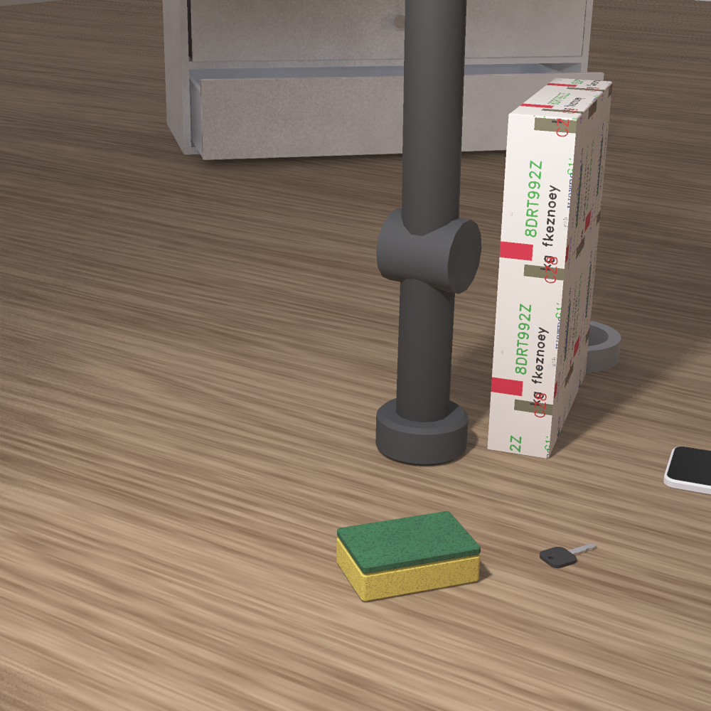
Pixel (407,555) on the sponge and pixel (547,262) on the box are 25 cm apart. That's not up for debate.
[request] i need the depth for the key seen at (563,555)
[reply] 78.4 cm.
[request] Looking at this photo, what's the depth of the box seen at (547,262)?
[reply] 86.9 cm.
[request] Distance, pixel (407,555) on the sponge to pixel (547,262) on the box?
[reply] 25 cm.
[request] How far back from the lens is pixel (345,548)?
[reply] 75.5 cm.
